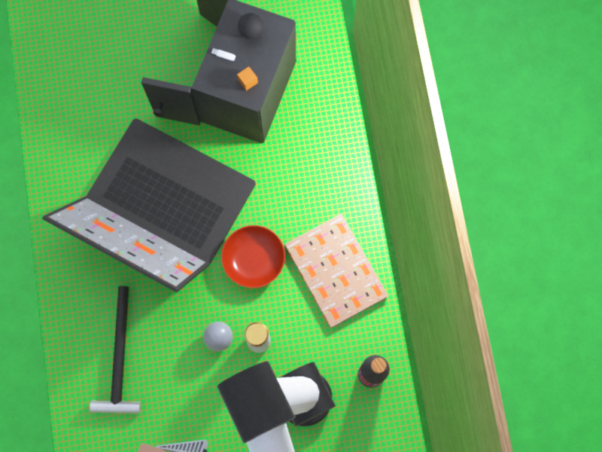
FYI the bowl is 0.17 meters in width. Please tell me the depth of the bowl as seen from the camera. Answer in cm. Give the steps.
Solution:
Actual size ≈ 17.0 cm (as stated)
Edge pixels: (221, 256), (284, 256)
Apparent size = 284 - 221 = 63 px
Focal length ≈ 980 px
Depth = focal length · actual size / apparent size = 980 · 17.0 / 63 = 264.4 cm
